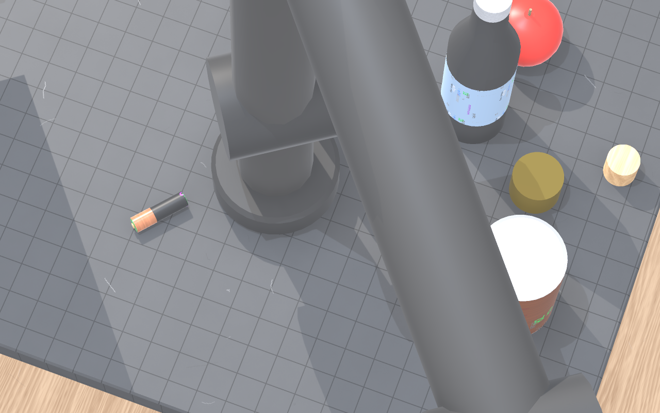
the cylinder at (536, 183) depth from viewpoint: 1.83 metres
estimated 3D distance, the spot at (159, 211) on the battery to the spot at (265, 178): 0.11 metres
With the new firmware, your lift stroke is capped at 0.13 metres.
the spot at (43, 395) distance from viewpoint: 2.46 metres
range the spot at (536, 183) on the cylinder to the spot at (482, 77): 0.13 metres
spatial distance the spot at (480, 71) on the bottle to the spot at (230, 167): 0.24 metres
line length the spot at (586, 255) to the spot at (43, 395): 0.84 metres
